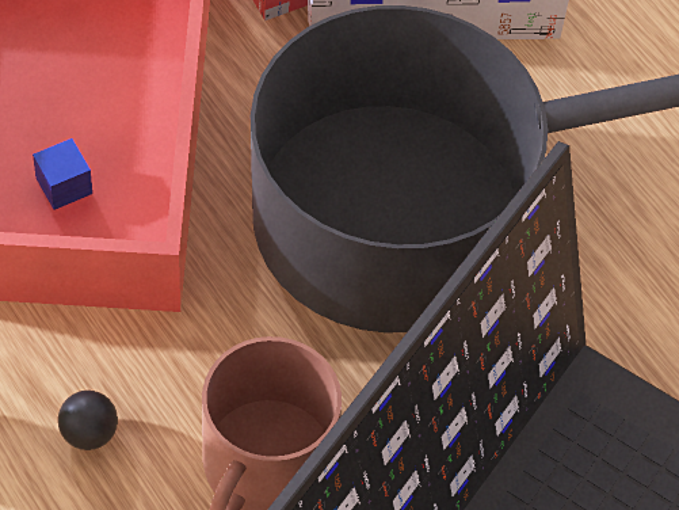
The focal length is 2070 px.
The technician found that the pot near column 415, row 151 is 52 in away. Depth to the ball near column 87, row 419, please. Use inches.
46.3 in.
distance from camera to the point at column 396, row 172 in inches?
That's 51.6 in.
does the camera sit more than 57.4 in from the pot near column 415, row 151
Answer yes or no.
no
